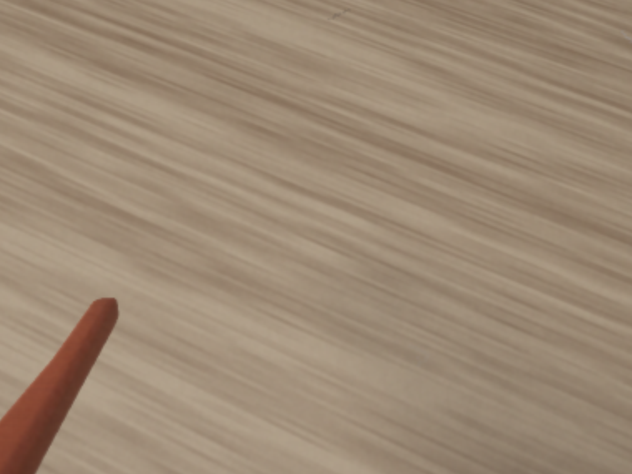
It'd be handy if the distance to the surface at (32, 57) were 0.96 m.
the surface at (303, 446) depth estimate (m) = 0.16
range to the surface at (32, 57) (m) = 0.21
